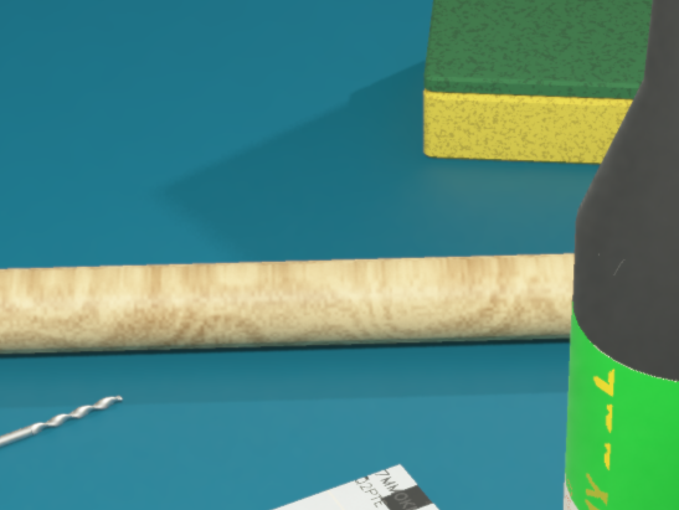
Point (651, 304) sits 68 centimeters from the camera.
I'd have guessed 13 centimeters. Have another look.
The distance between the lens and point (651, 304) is 68 centimeters.
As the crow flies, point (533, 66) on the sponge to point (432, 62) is 3 centimeters.
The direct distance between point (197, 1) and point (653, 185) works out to 40 centimeters.
